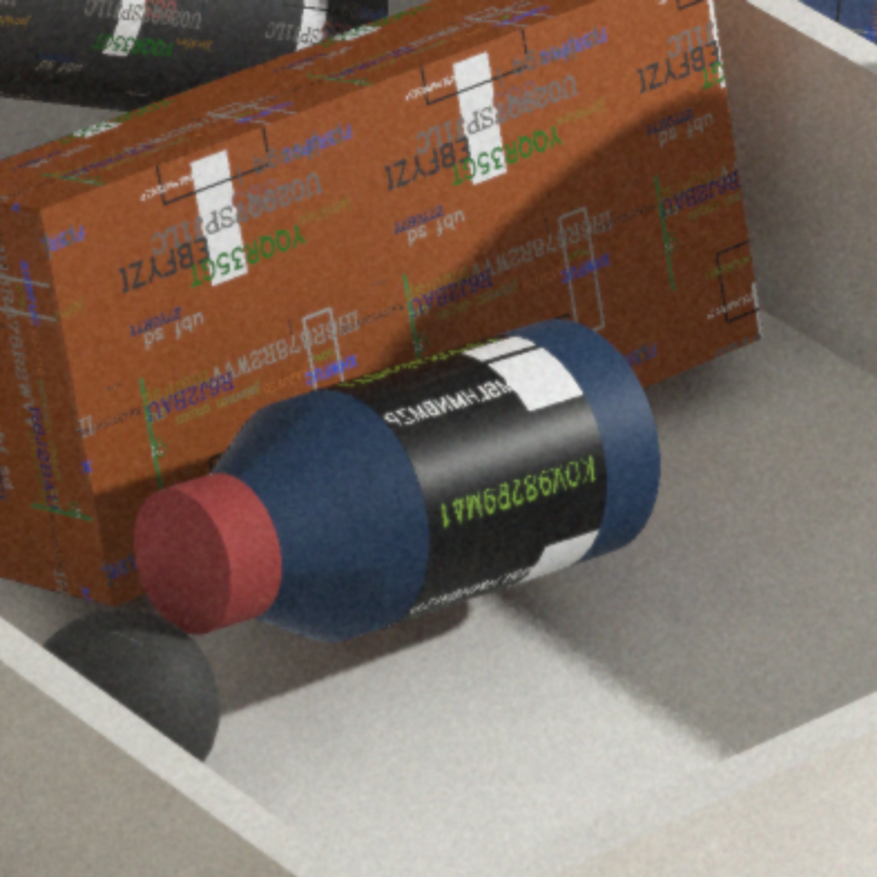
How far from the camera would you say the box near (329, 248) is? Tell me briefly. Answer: The depth is 1.48 meters.
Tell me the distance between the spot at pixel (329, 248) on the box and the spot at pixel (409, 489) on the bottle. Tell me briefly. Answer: About 0.08 meters apart.
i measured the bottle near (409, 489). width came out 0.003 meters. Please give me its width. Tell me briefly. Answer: 0.003 meters can't be right. It looks like about 0.05 meters.
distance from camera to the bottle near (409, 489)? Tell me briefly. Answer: It's roughly 1.42 meters from the lens.
